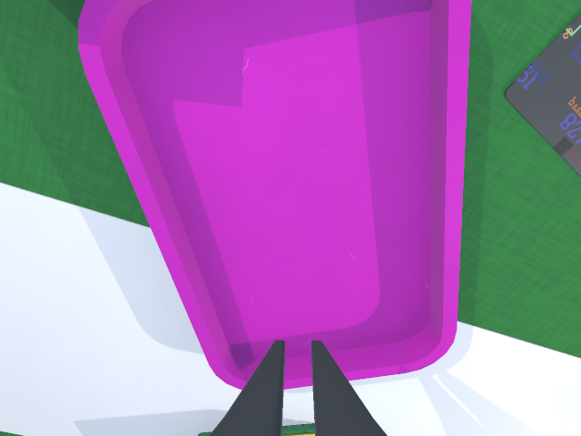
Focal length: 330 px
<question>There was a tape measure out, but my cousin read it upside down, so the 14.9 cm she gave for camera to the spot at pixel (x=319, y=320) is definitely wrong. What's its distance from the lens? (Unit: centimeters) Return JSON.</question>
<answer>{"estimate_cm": 18.8}</answer>
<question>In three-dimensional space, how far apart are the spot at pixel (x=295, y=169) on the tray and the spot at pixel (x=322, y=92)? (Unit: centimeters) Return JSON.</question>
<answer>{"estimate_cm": 3.5}</answer>
